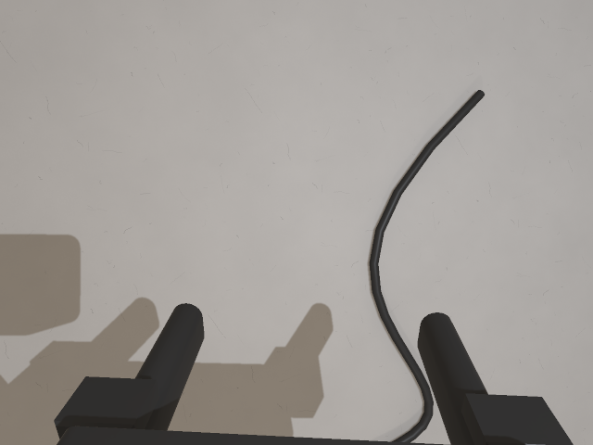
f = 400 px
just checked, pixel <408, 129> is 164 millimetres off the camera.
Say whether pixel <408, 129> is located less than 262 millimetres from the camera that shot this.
yes
